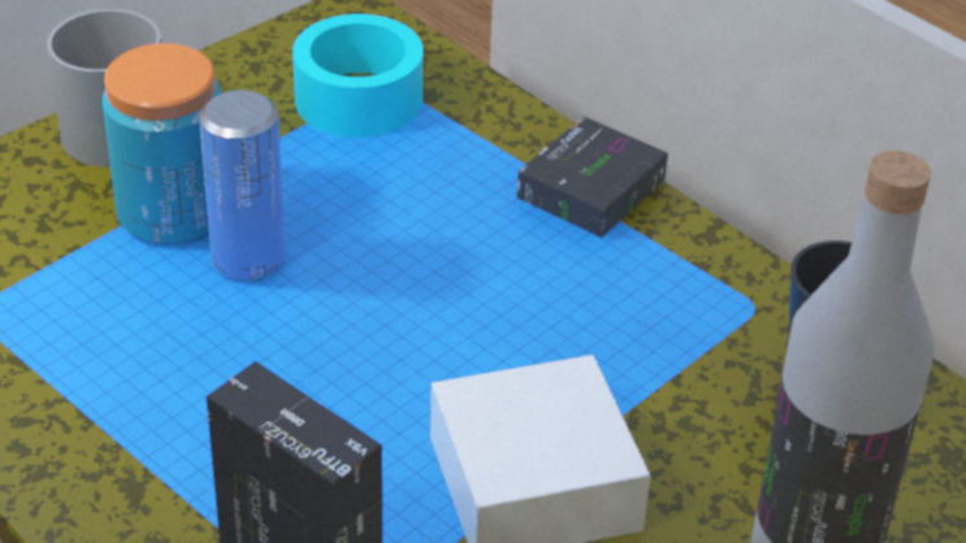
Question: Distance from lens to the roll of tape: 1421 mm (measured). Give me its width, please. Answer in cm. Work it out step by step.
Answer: Distance: about 142.1 cm (your figure)
Edges: (294, 75), (421, 75)
Span in pixels = 421 - 294 = 127 px
Focal length: about 1820 px
Physical span = distance * span in pixels / focal length = 142.1 * 127 / 1820 = 9.9 cm
